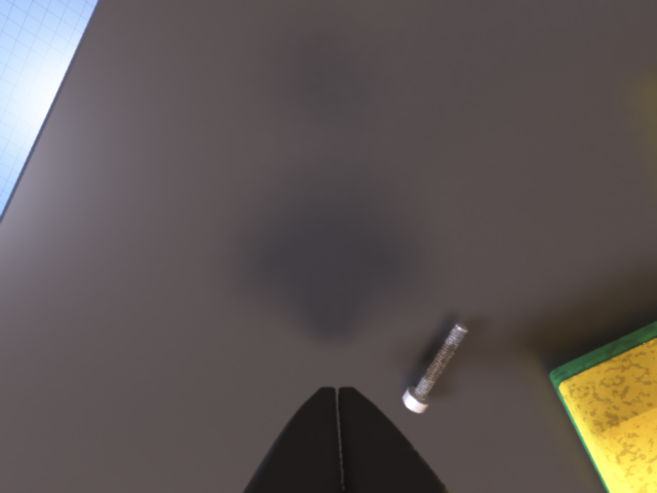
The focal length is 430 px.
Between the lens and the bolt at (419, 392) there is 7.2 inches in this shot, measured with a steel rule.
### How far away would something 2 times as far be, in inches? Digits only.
14.4

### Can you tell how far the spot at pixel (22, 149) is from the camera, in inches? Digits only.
42.7

